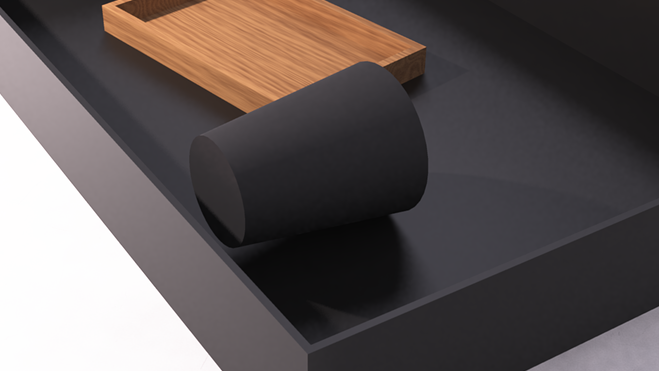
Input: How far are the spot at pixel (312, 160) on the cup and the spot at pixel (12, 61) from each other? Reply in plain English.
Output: 10 inches or so.
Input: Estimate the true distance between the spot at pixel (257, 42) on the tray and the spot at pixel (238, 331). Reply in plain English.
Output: Somewhere around 14.6 inches.
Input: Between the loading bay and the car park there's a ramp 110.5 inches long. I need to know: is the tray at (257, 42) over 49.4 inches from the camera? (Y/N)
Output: N
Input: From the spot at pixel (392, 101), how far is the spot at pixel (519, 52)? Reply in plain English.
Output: I'd say 10.4 inches.
